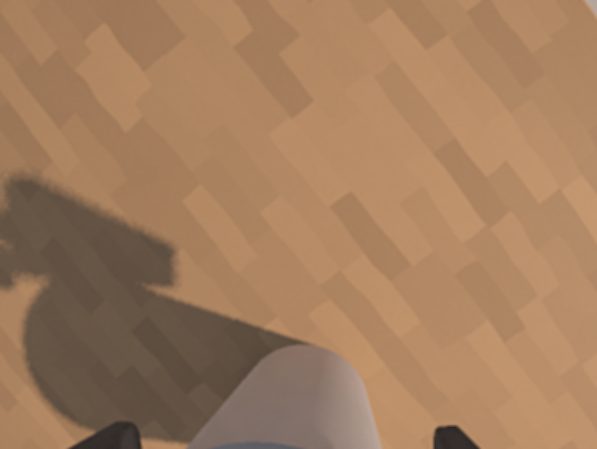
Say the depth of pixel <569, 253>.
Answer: Somewhere near 206 mm.
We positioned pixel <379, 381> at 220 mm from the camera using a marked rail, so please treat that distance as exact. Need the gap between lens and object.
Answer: From what you told me, 220 mm.
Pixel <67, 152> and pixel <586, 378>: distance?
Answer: It comes to 232 mm.
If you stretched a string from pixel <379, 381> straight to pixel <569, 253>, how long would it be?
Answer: It comes to 90 mm.
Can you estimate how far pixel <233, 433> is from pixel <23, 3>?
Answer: I get 194 mm.
